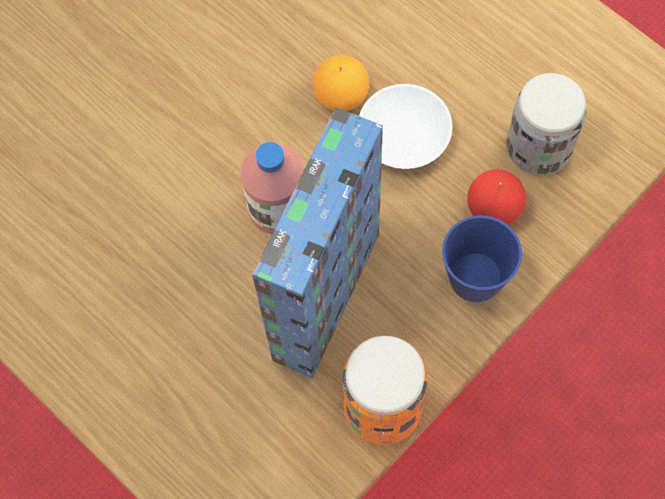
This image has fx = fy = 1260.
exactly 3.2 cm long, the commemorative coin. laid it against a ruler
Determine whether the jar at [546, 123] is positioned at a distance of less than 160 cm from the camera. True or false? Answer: true
